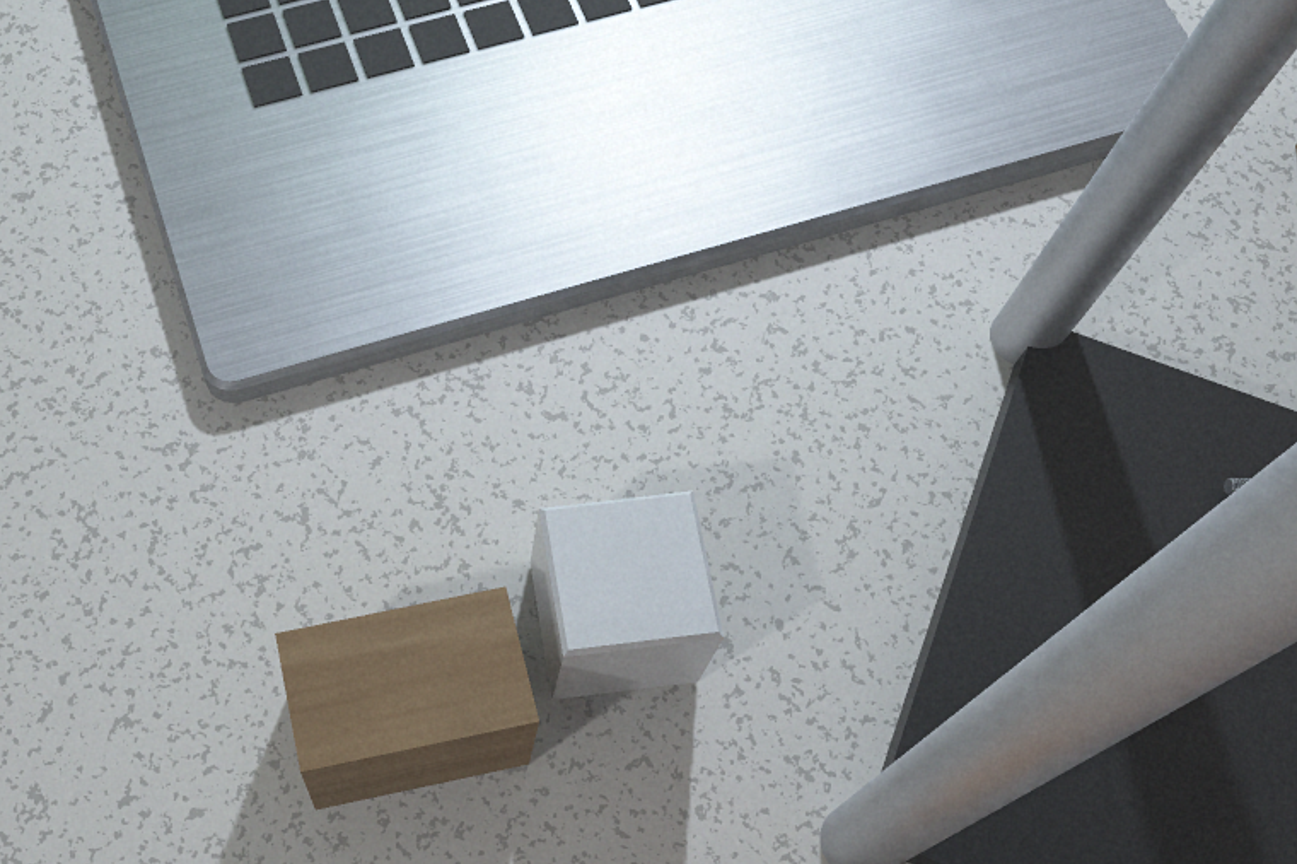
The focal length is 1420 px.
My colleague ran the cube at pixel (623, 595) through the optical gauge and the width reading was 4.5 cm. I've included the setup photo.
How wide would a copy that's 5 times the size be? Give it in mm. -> Going by the figure you gave, it's 225 millimetres.
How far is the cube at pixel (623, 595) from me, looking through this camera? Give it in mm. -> The camera is 367 millimetres from the cube at pixel (623, 595).
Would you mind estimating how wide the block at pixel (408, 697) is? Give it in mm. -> 59 millimetres
